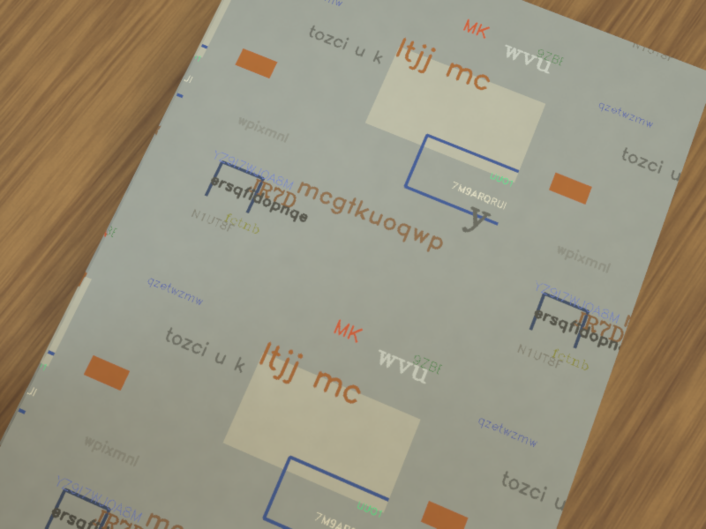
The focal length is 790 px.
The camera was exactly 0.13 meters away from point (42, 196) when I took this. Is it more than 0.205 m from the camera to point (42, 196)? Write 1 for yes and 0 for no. 0
